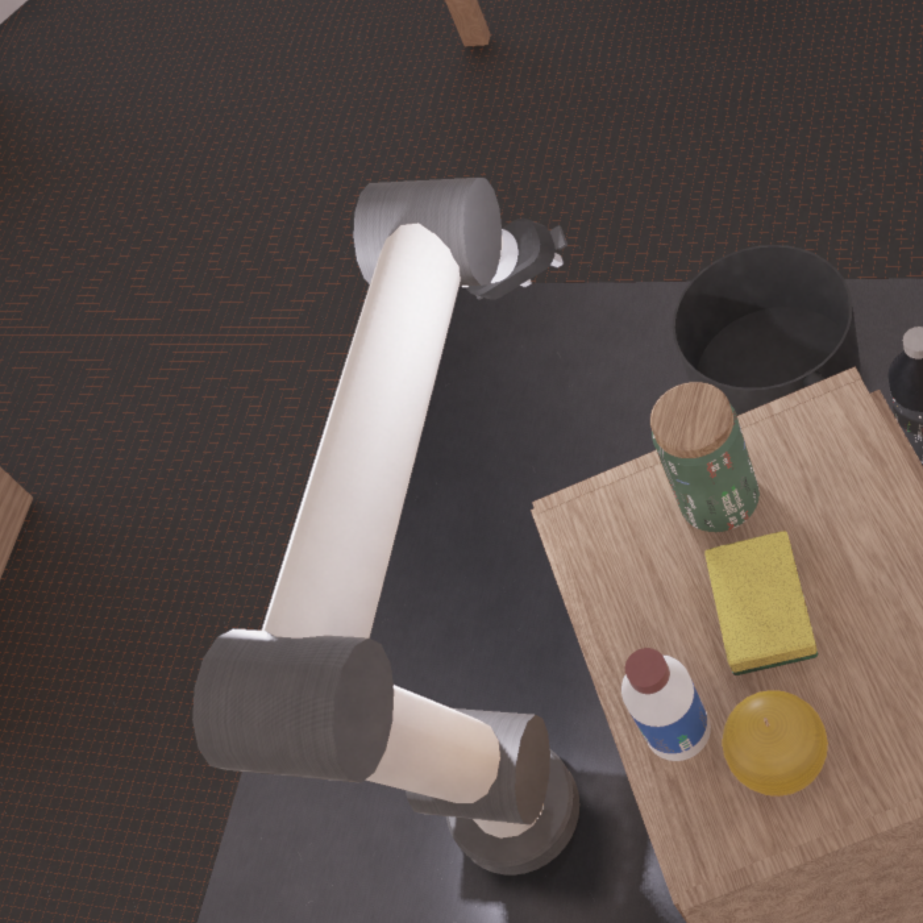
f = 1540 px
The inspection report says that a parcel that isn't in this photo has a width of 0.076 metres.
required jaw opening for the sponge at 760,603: 0.066 metres
